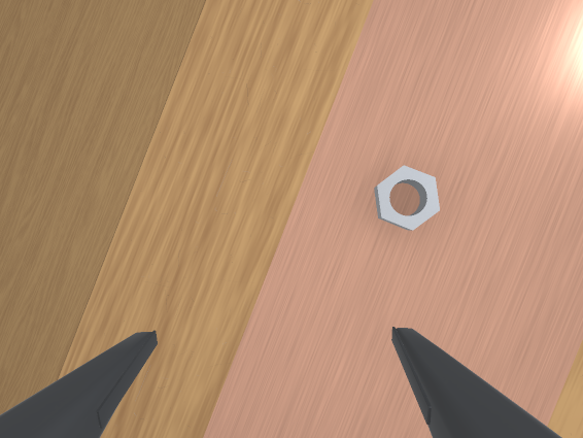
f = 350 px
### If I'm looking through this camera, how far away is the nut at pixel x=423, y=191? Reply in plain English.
The range from the camera to the nut at pixel x=423, y=191 is 234mm.

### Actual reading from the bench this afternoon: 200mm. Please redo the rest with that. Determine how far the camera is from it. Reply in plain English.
The distance between the lens and the nut at pixel x=423, y=191 is 200mm.

